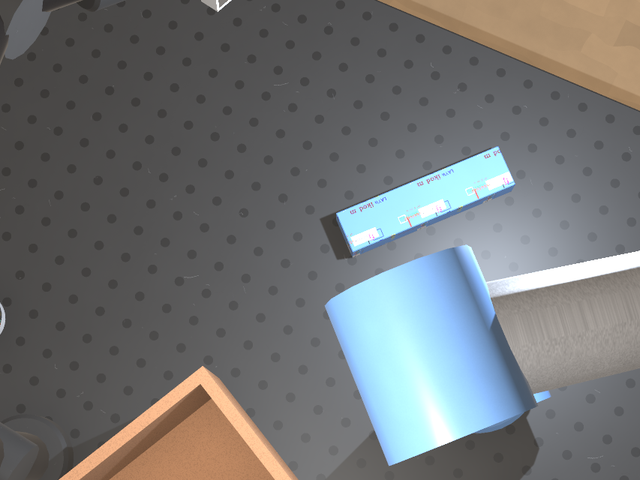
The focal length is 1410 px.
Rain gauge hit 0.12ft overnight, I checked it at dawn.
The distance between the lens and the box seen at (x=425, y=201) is 5ft.
